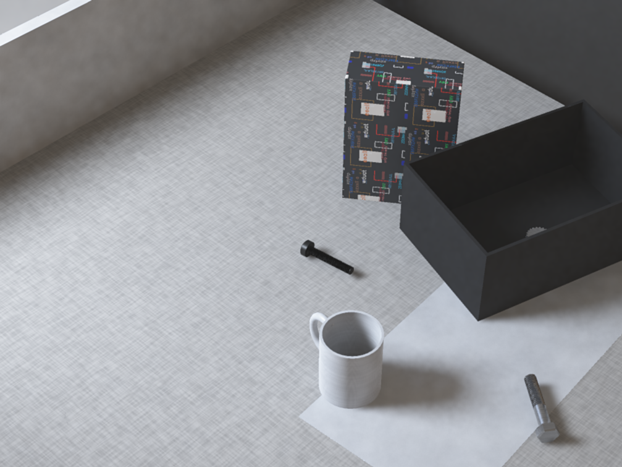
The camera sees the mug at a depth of 157 cm.
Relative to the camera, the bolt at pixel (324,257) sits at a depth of 178 cm.
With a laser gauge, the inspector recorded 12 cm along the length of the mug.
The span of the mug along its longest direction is 12 cm.
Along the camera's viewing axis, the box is 179 cm out.
